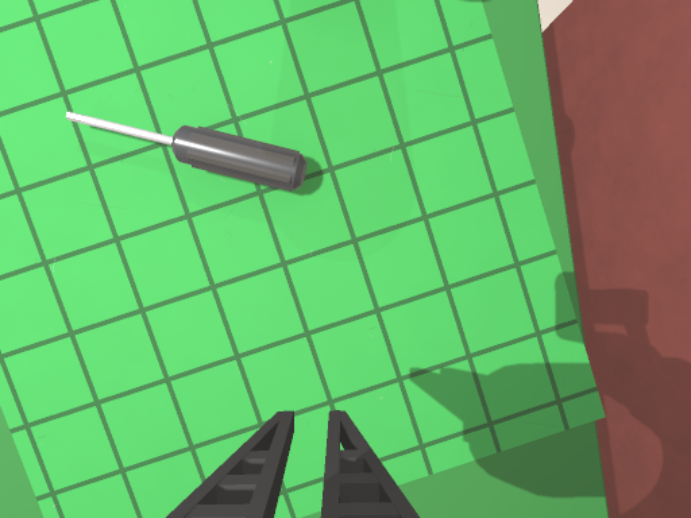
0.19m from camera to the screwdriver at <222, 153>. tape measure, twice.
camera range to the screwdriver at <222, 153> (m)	0.19
